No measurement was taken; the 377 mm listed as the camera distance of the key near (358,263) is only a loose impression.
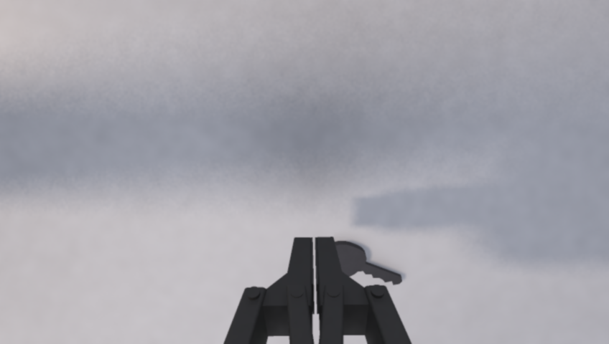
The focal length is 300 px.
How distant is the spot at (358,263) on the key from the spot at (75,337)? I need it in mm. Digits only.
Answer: 197
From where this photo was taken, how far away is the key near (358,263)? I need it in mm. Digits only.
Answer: 175
